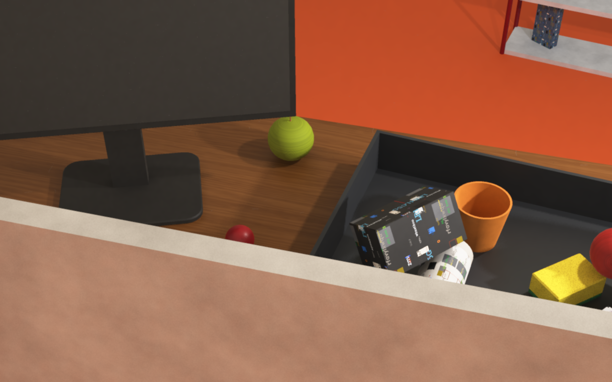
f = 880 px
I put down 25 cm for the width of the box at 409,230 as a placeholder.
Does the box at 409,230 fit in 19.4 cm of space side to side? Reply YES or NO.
YES

